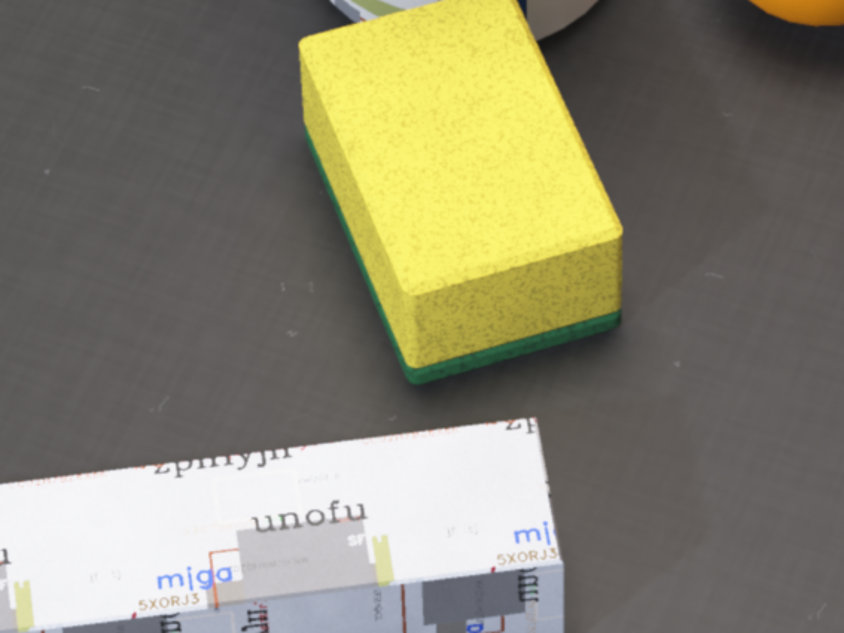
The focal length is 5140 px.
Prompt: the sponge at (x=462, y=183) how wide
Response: approximately 7 cm

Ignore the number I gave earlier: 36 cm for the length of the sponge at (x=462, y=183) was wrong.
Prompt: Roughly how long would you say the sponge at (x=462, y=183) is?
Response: approximately 10 cm

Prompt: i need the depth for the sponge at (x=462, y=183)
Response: approximately 128 cm

